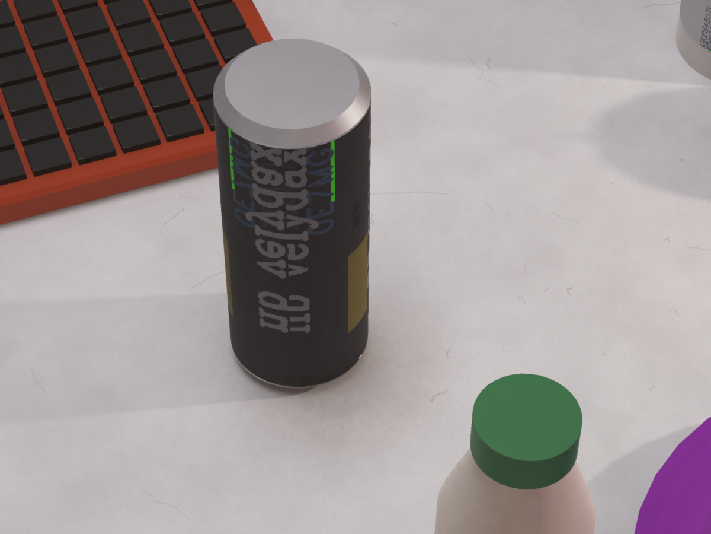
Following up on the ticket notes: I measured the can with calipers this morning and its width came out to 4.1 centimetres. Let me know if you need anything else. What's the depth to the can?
About 48.8 centimetres.
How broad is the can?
4.1 centimetres.
